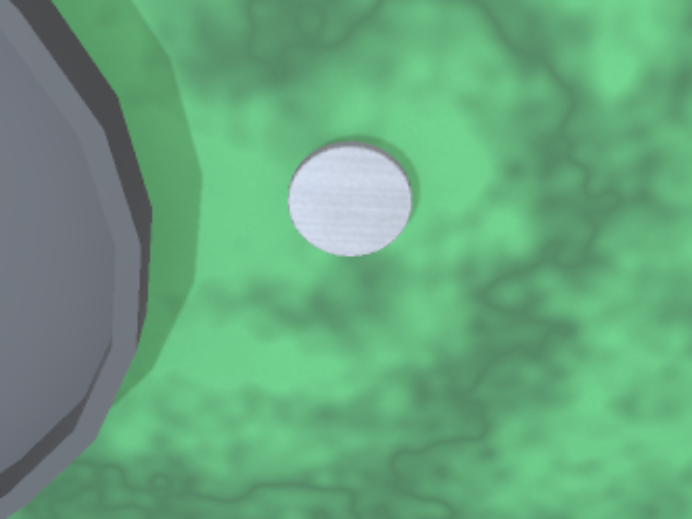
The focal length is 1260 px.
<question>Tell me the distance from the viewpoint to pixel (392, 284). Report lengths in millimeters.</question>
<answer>197 mm</answer>
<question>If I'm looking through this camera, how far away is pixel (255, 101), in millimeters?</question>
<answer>182 mm</answer>
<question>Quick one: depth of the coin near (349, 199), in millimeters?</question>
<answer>187 mm</answer>
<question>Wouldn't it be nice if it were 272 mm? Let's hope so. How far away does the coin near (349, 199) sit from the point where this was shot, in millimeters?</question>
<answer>187 mm</answer>
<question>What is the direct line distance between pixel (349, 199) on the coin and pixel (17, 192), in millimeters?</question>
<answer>48 mm</answer>
